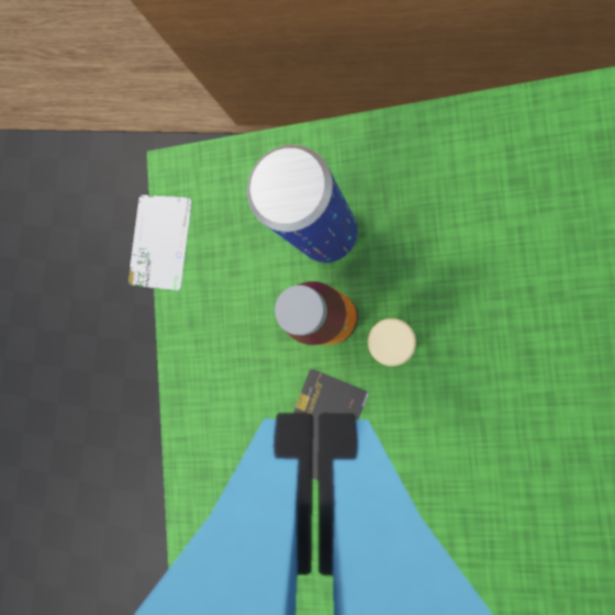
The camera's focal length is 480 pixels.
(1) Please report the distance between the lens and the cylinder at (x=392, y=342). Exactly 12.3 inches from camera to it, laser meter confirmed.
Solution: The camera is 12.3 inches from the cylinder at (x=392, y=342).
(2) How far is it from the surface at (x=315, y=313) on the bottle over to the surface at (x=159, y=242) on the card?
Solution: 8.8 inches
